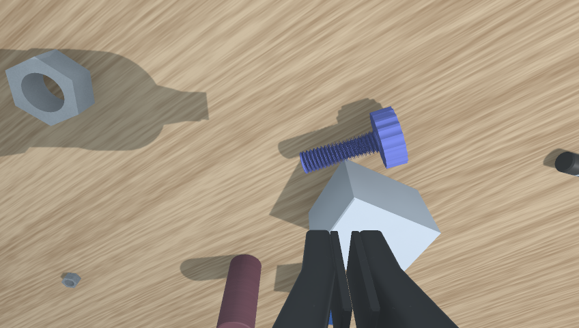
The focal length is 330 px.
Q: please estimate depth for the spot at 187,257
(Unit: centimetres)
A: 30.3 cm
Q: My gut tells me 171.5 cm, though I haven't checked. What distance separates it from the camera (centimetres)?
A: 30.3 cm
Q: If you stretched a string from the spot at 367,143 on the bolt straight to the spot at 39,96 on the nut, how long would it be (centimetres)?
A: 21.5 cm
